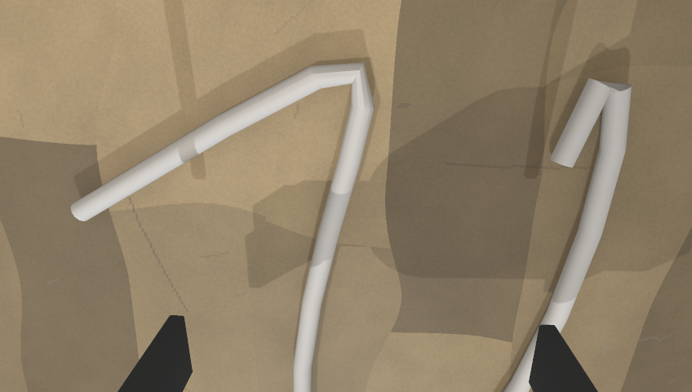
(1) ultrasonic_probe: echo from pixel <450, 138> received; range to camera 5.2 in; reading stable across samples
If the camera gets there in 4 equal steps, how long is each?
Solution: 1.3 in
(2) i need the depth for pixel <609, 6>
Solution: About 4.7 in
